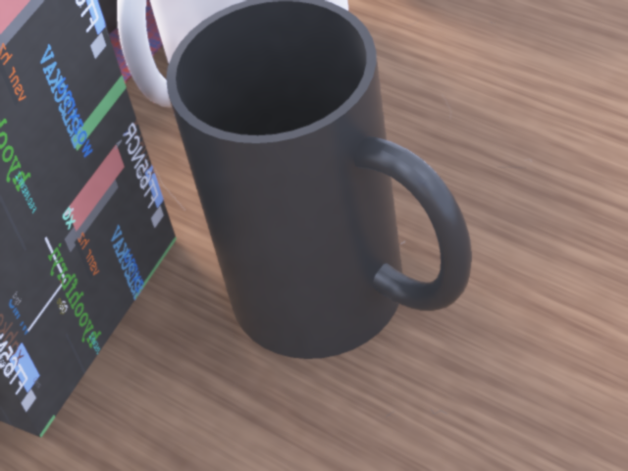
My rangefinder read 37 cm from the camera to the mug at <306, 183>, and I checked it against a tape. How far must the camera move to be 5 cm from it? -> 32 cm
